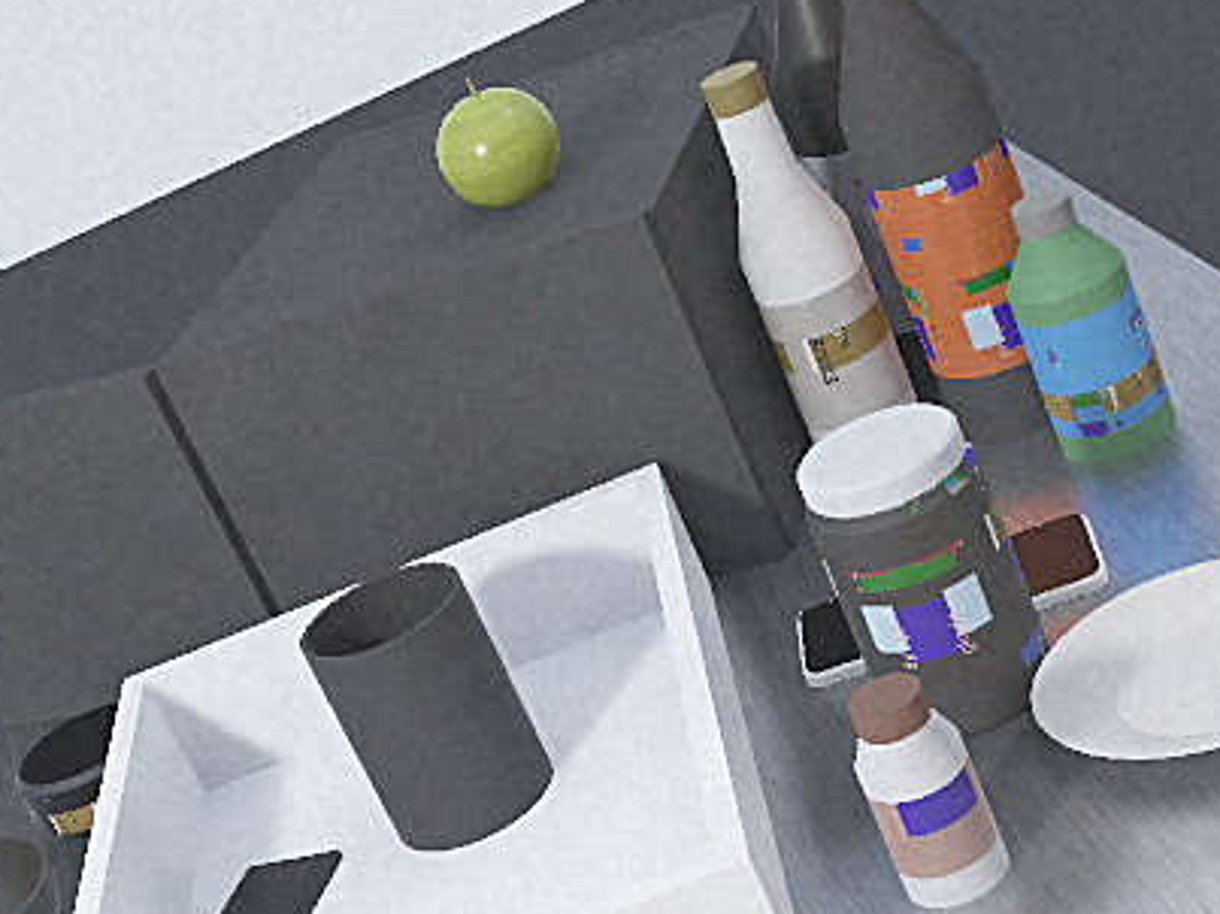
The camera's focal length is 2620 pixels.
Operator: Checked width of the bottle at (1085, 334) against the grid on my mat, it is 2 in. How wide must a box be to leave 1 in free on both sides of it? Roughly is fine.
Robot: 4 in
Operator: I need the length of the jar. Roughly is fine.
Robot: ~5 in
